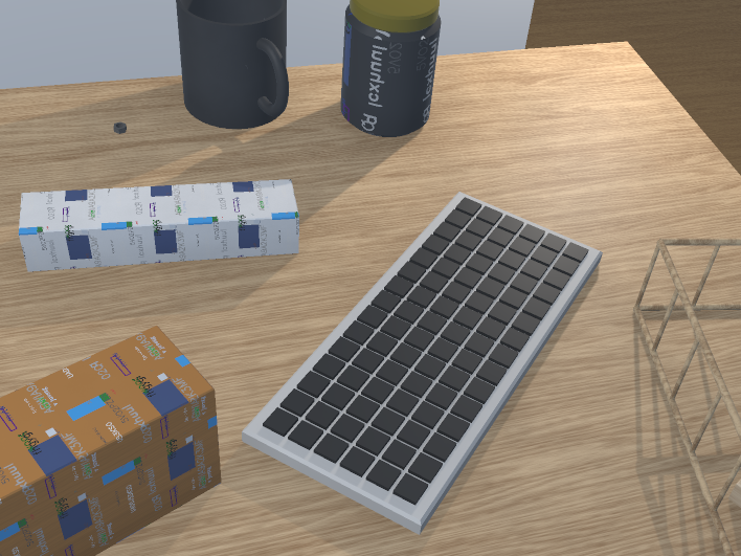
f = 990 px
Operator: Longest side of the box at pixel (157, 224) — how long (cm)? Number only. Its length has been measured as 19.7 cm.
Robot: 19.7
